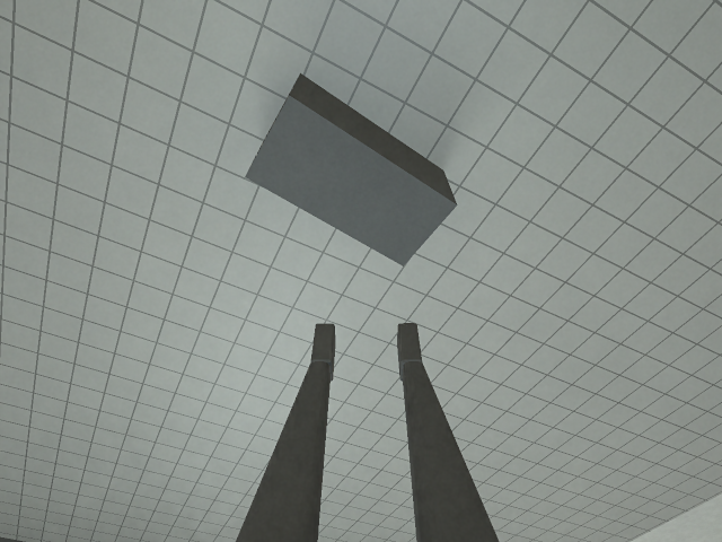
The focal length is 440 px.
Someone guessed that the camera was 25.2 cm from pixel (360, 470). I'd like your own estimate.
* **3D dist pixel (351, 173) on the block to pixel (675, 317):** 20.9 cm
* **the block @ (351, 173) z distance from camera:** 16 cm
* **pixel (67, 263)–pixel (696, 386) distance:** 37.8 cm
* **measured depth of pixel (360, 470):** 33.7 cm
